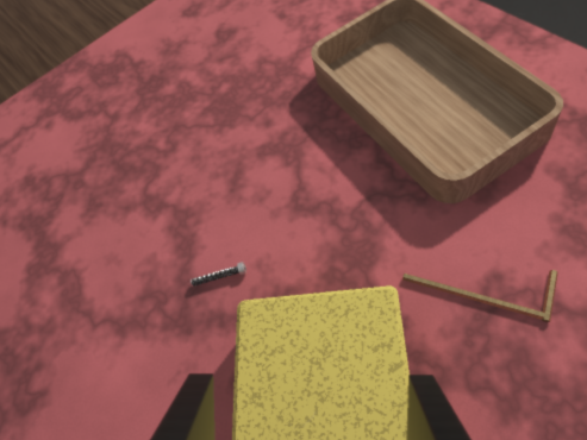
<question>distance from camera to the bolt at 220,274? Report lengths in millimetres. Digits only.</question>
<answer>237</answer>
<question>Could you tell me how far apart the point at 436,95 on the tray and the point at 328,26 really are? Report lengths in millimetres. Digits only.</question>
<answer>94</answer>
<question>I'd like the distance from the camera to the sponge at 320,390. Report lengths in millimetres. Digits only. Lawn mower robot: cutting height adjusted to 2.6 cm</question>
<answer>182</answer>
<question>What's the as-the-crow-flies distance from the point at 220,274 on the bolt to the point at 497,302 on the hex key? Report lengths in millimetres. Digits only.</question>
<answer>125</answer>
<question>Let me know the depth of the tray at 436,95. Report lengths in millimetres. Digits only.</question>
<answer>265</answer>
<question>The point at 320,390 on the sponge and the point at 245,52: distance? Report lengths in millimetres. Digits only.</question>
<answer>223</answer>
